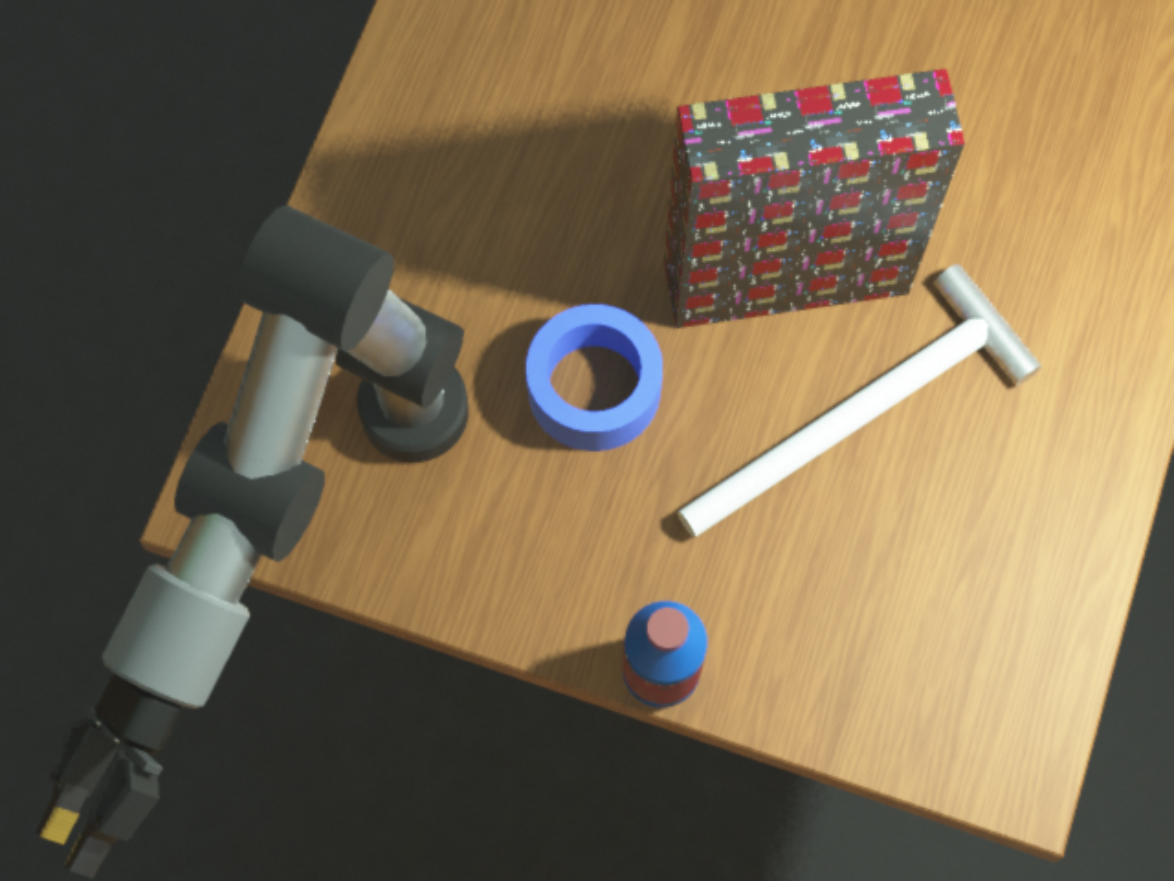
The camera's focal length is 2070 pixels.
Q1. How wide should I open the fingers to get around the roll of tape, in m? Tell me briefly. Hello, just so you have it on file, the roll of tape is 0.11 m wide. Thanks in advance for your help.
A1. 0.11 m

